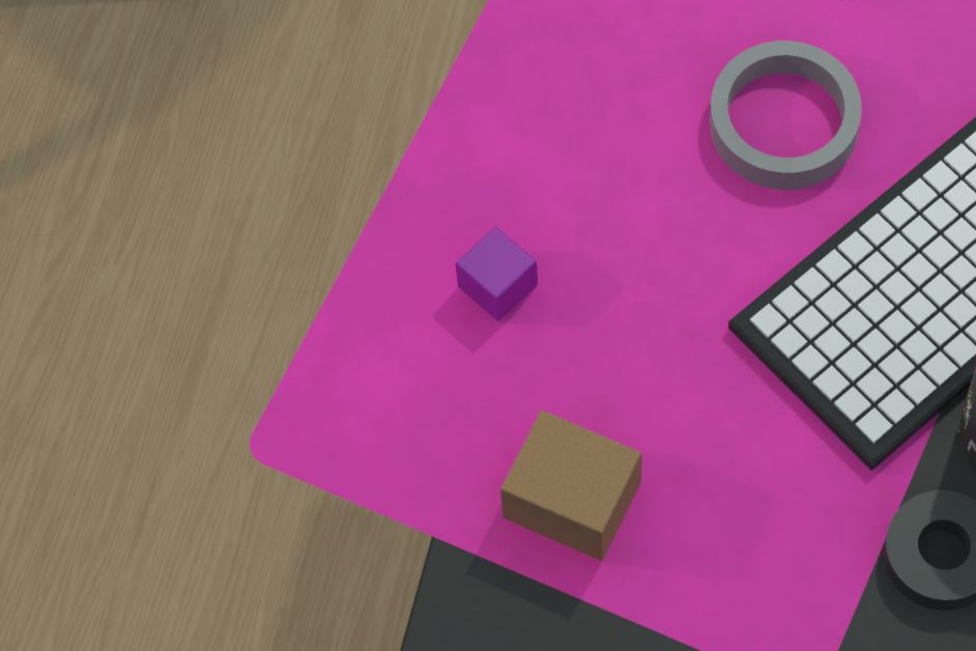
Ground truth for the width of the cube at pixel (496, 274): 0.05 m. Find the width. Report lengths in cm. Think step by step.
Physical size = 5.0 cm (given)
There's nothing to calculate: the width is 5.0 cm.
